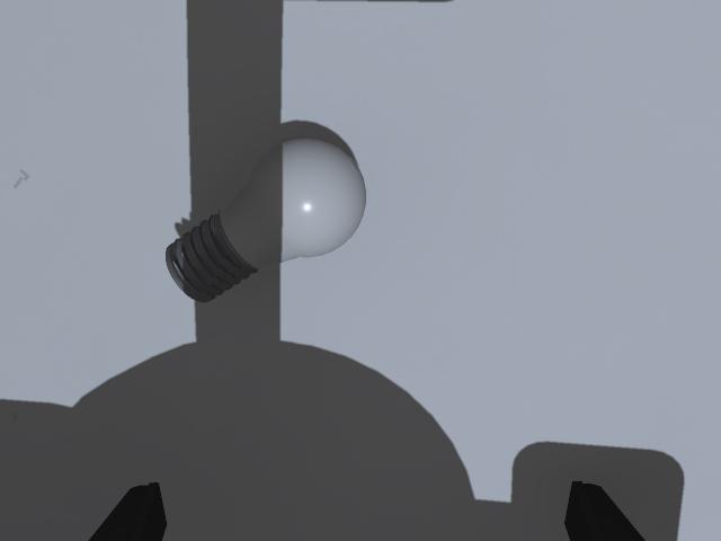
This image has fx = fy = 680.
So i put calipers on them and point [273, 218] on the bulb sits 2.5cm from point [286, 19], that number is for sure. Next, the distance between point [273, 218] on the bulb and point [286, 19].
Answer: 2.5cm
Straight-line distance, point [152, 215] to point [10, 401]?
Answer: 3.8cm
